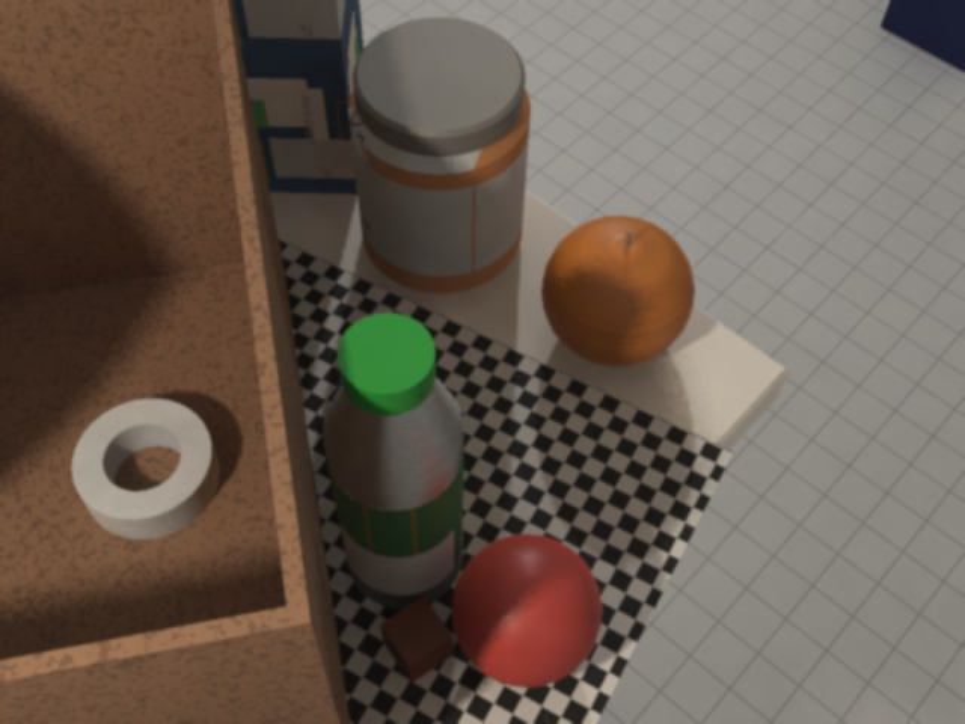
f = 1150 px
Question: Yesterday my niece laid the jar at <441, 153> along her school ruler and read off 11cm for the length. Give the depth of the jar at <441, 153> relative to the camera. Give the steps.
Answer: Physical size ≈ 11.0 cm, as given
Opposite edges: (439, 17), (439, 291)
Size in pixels = 291 - 17 = 274 px
Depth = focal length * physical size / size in pixels = 1150 * 11.0 / 274 = 46.2 cm
